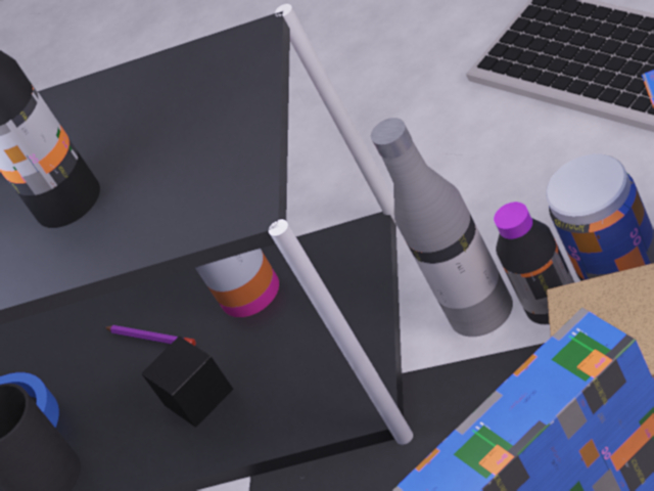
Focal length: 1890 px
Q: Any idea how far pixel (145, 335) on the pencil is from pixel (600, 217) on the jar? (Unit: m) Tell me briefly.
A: Roughly 0.47 m in a straight line.
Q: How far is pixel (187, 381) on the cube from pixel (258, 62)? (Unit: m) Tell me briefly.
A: Straight line: 0.29 m.
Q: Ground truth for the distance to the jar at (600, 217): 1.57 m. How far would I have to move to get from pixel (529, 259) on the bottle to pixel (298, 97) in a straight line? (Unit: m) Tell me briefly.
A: I get 0.48 m.
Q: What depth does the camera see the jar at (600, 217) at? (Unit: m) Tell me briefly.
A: Using the given value, 1.57 m.
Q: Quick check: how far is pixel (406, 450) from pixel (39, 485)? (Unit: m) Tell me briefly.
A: It comes to 0.34 m.
